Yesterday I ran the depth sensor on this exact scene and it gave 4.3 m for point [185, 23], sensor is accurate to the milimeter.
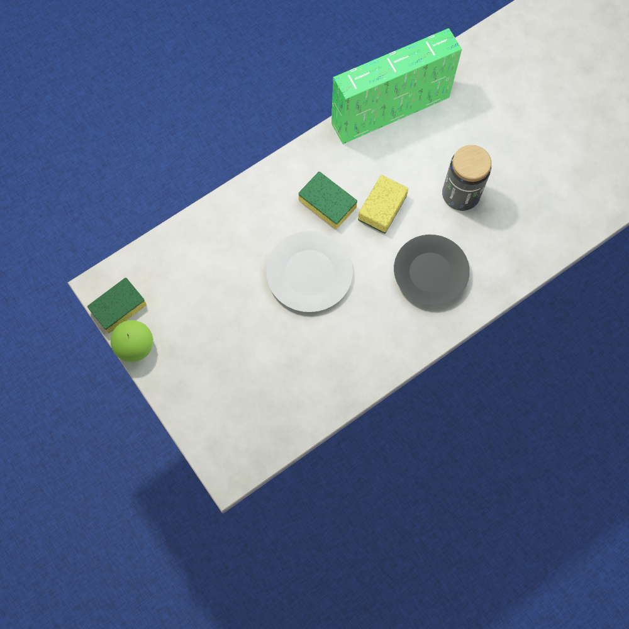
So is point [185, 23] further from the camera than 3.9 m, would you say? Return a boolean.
True
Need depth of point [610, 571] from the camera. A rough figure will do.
3.5 m.
